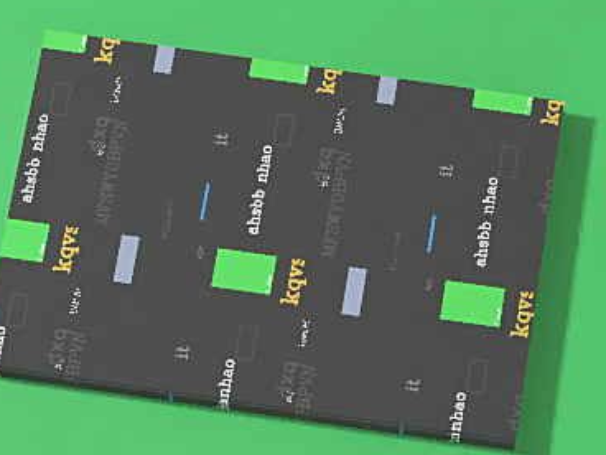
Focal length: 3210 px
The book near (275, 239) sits 46.5 inches from the camera.
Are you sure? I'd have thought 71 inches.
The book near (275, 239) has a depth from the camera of 46.5 inches.
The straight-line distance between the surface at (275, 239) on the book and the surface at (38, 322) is 3.6 inches.
